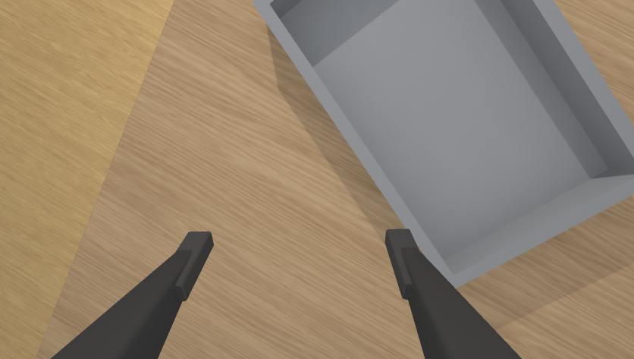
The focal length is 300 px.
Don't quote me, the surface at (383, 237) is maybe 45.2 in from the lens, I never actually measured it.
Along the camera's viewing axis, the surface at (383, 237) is 8.2 in out.
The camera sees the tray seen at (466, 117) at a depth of 7.3 in.
